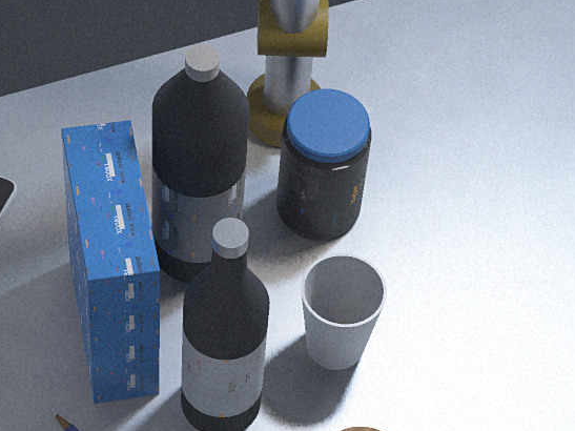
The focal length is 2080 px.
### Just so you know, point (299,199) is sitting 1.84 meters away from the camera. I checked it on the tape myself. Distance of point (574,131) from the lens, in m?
1.97 meters.

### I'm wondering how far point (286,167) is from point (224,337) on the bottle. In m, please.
0.24 meters.

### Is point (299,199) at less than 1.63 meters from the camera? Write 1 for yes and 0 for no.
0

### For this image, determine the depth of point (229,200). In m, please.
1.76 meters.

